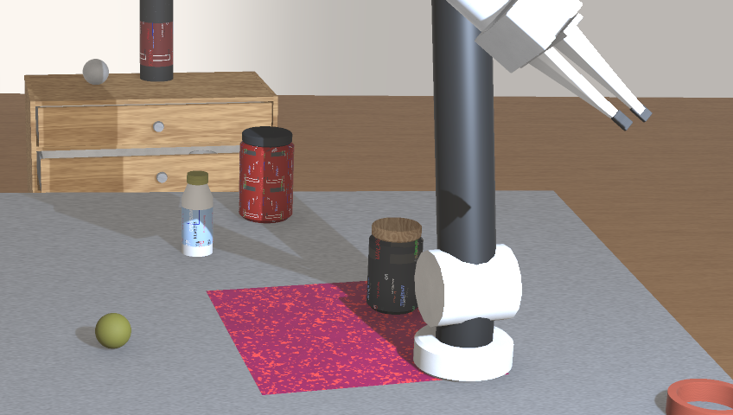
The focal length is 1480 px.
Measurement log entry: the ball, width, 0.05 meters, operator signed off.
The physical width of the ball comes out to 0.05 meters.
